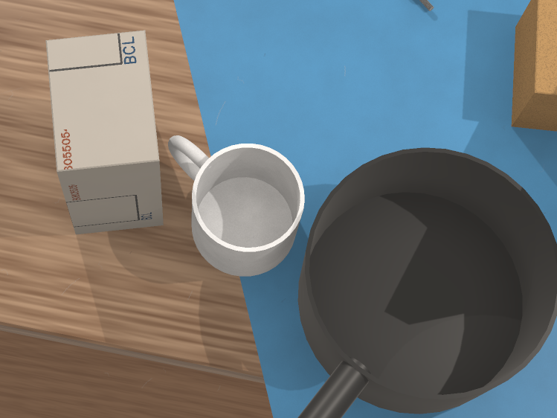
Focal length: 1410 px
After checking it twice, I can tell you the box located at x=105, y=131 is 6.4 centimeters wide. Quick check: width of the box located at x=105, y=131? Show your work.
True span ≈ 6.4 cm (your figure)
So the width is 6.4 cm.
